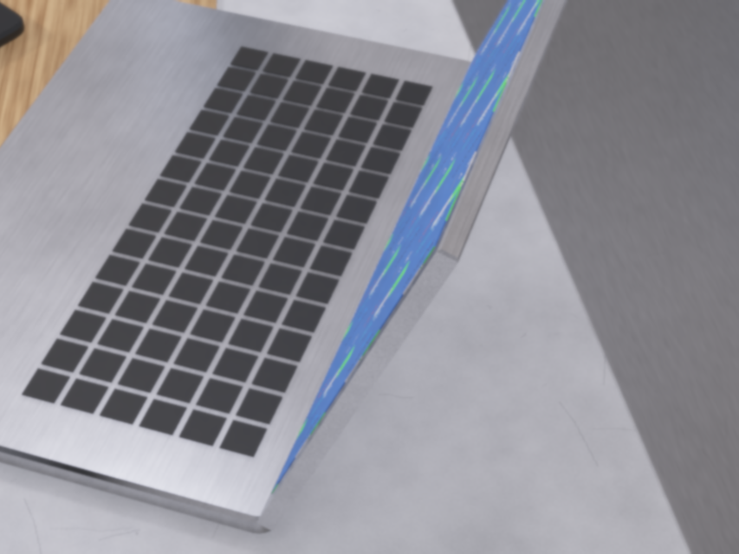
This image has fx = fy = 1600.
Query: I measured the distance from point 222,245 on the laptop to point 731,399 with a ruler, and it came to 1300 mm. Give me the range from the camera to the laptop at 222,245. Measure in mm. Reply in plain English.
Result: Depth: 905 mm.
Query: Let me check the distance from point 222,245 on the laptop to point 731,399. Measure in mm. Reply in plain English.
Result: 1300 mm
